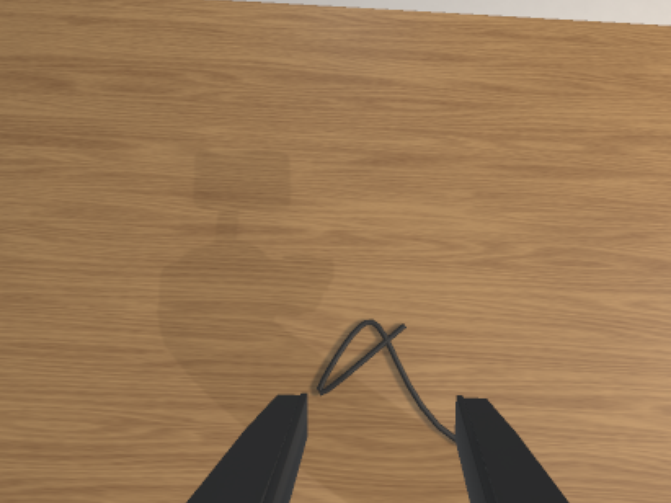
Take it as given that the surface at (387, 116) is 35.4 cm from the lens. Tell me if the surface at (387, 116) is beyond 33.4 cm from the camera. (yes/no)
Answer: Yes.
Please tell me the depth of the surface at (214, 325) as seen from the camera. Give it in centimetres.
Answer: About 32.9 cm.
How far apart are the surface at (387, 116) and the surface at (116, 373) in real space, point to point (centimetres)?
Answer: About 26 cm.
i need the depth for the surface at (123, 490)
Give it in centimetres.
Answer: About 31.2 cm.
